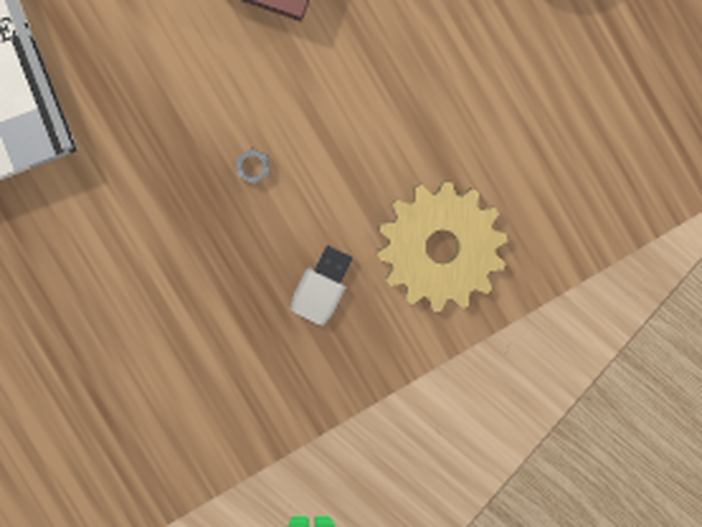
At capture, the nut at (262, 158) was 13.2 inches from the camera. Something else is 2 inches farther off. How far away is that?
15.2 inches

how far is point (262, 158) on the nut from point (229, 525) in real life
approx. 5.5 inches

